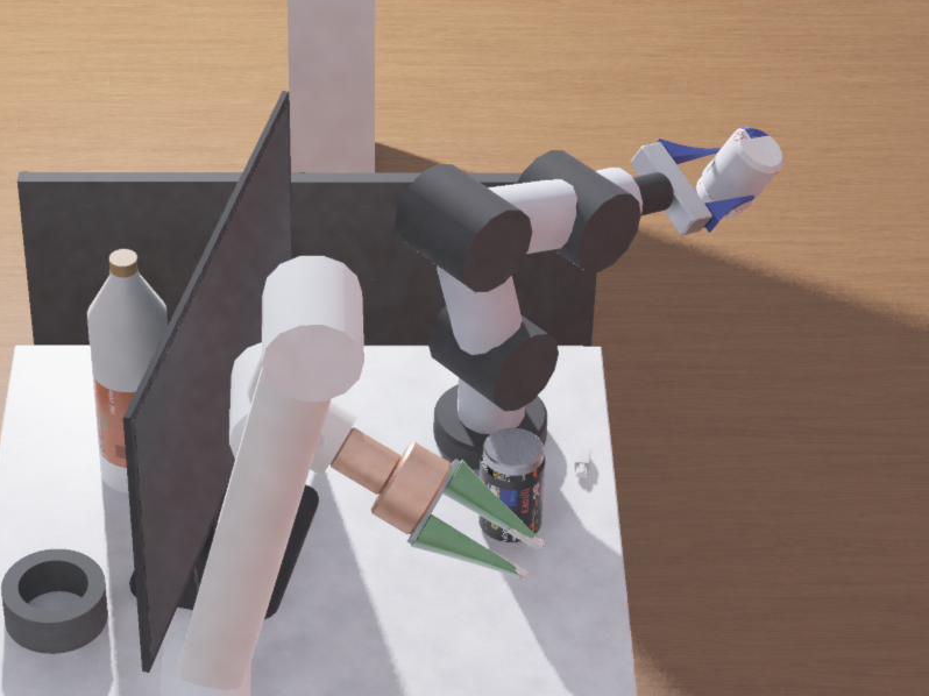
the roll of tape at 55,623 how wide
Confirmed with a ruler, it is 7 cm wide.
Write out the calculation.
Actual span ~ 7.0 cm (from the question)
Answer: 7.0 cm
